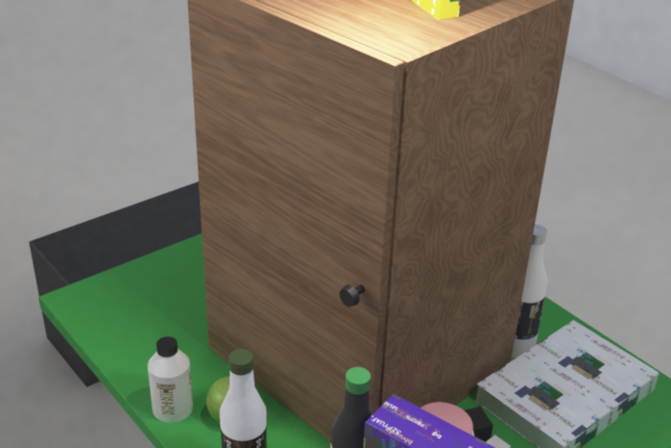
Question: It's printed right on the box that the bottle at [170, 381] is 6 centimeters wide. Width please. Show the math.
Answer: Actual size ~ 6.0 cm (given)
No estimate is needed, so the answer is 6.0 cm.
